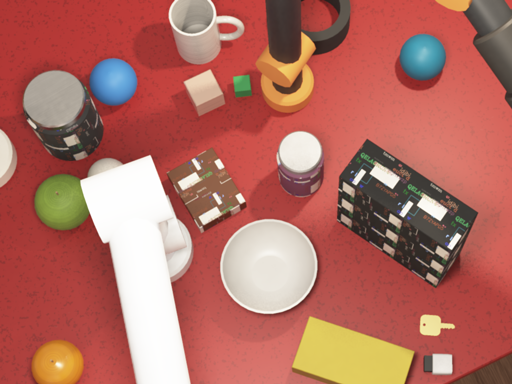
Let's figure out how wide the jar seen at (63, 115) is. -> 0.09 meters.
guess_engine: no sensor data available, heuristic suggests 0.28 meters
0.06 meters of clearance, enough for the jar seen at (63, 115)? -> No.
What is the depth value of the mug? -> 1.77 meters.
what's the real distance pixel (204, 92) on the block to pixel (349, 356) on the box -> 0.42 meters.
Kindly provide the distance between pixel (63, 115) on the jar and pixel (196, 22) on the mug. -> 0.28 meters.
